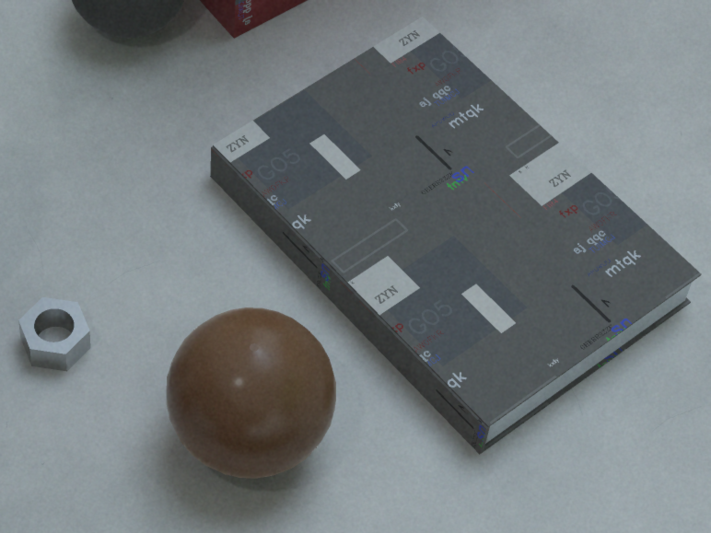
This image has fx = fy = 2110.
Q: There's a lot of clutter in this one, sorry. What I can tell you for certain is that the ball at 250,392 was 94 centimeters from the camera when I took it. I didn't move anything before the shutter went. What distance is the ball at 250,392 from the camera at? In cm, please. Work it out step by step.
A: Distance ≈ 94.0 cm (from the question)
No estimate is needed, so the answer is 94.0 cm.
